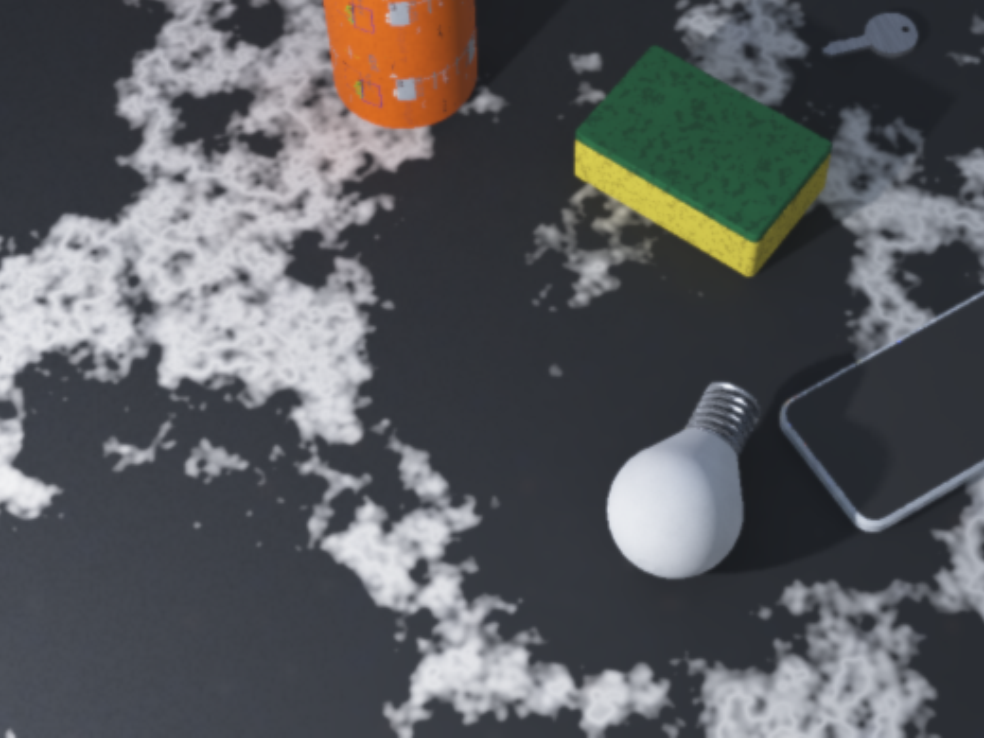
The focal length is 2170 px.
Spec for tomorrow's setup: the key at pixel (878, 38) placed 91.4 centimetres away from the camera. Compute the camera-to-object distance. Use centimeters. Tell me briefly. 105.3 centimetres.
